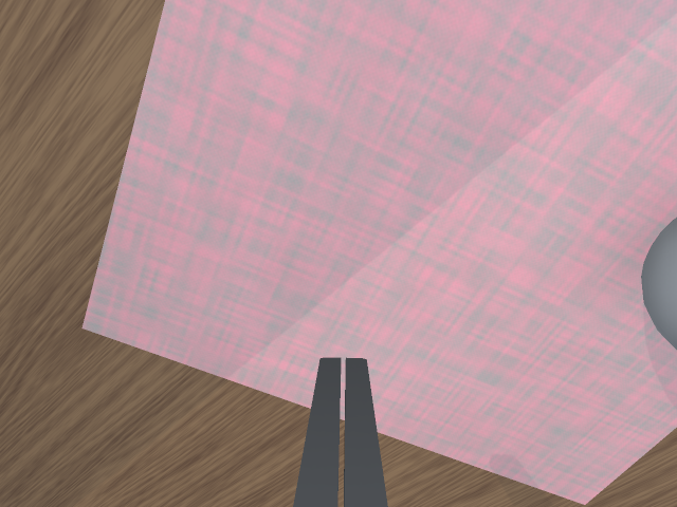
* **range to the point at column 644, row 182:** 14.4 cm.
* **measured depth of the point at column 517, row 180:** 14.4 cm.
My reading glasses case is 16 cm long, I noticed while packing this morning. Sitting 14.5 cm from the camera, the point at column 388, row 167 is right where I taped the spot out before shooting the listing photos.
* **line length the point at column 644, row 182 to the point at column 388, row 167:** 8.4 cm.
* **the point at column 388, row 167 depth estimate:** 14.5 cm.
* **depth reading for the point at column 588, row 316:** 17.1 cm.
